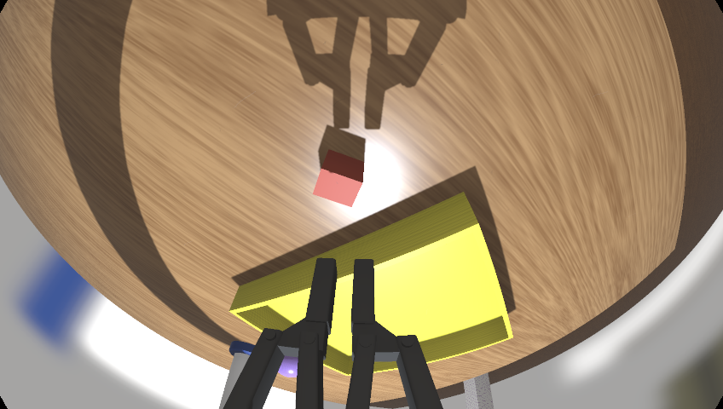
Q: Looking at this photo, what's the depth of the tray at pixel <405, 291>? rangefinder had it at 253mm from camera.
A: 253mm
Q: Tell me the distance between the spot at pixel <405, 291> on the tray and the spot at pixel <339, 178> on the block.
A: 161mm
